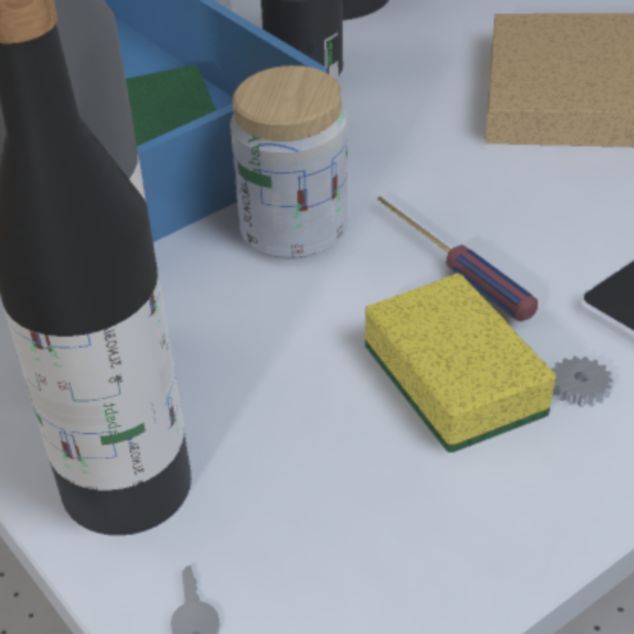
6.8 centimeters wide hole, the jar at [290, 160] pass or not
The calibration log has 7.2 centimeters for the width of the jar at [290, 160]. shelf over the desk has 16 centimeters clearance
No.

